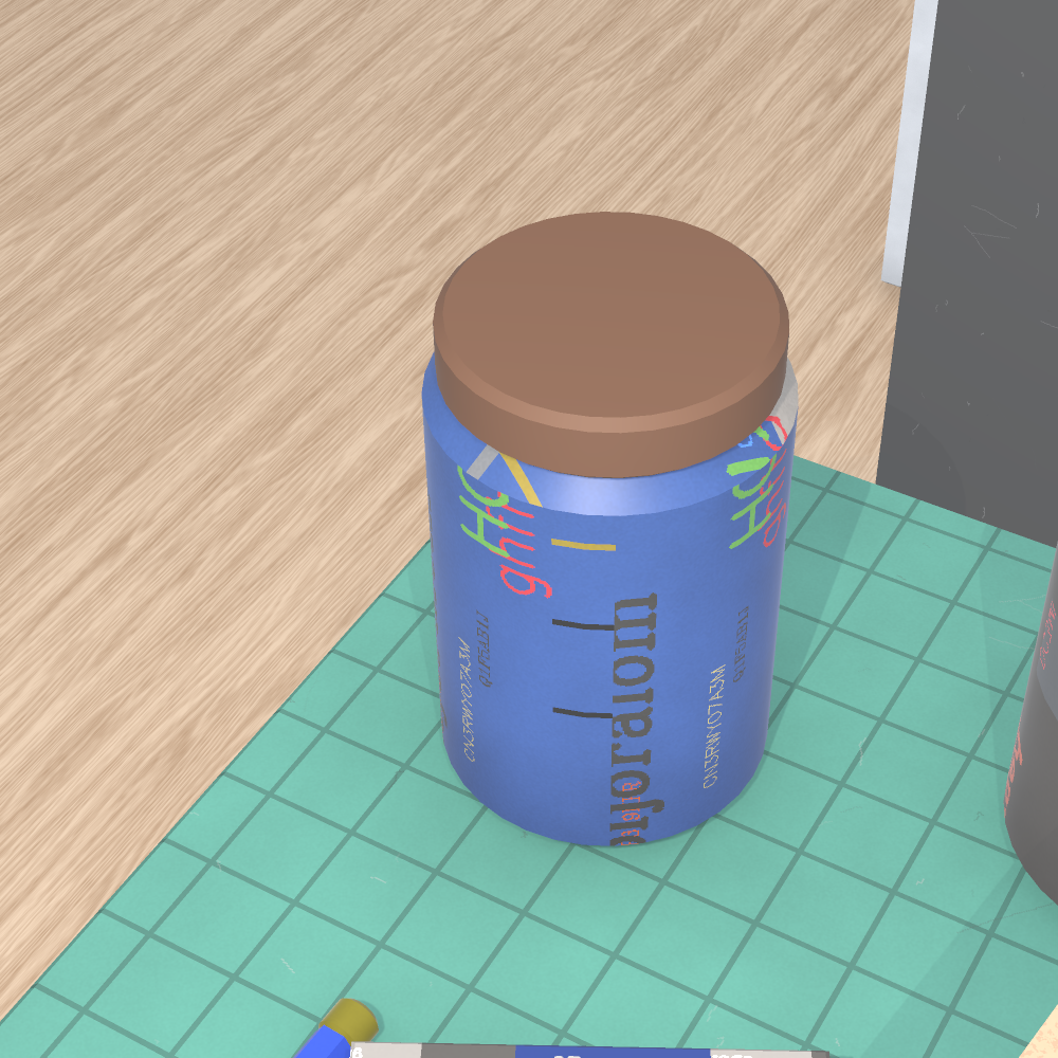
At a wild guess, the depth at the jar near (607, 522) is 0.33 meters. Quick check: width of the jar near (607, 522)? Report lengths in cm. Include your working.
Depth ≈ 44.3 cm
Edge pixels: (431, 539), (787, 518)
Span in pixels = √((787 − 431)² + (539 − 518)²) = 357 px
Focal length ≈ 2170 px
Physical span = depth × span in pixels / focal length = 44.3 × 357 / 2170 = 7.3 cm
